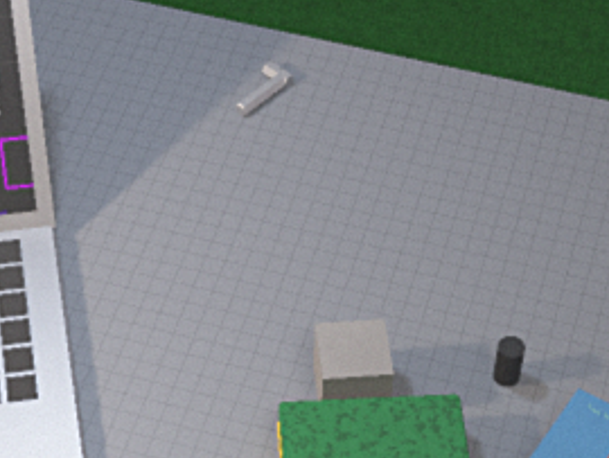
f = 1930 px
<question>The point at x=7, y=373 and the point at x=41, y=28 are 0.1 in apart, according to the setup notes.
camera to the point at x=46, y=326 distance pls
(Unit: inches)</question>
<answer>I'd say 40.6 in.</answer>
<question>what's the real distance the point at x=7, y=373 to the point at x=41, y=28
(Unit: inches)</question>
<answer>That 0.1 in doesn't fit this picture. I'd estimate 10.9 in.</answer>
